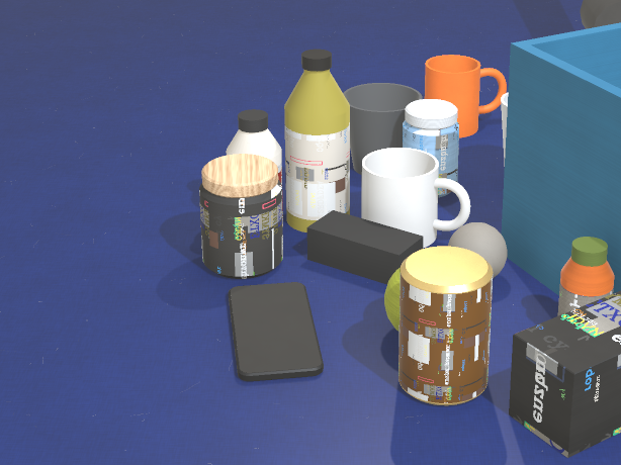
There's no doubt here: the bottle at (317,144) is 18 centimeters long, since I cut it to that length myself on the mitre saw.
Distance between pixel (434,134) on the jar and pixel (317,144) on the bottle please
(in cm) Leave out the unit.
15
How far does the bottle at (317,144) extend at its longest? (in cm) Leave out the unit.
18
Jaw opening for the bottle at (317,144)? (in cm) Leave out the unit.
7
